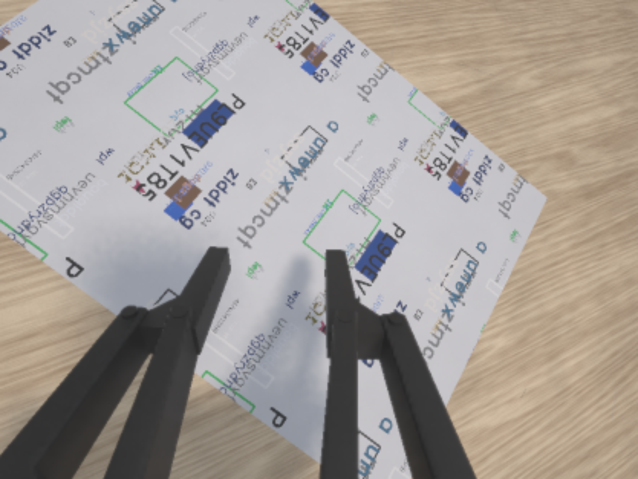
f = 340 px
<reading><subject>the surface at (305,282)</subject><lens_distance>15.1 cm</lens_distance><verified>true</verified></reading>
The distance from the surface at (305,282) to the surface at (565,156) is 17.5 cm.
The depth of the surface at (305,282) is 15.1 cm.
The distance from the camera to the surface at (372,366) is 15.2 cm.
